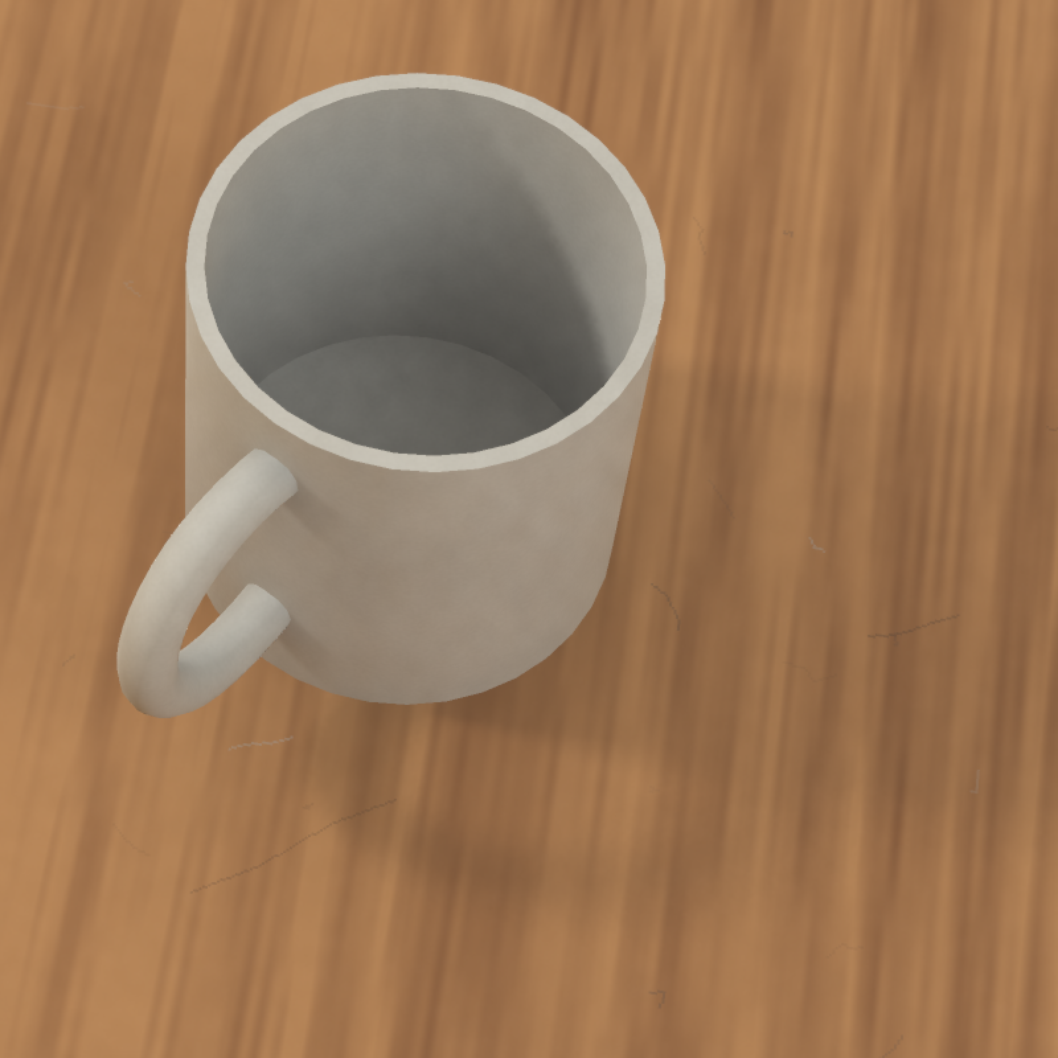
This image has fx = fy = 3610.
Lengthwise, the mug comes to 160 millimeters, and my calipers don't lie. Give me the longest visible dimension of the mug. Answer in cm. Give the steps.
Real size: about 16.0 cm, as given
No estimate is needed, so the answer is 16.0 cm.
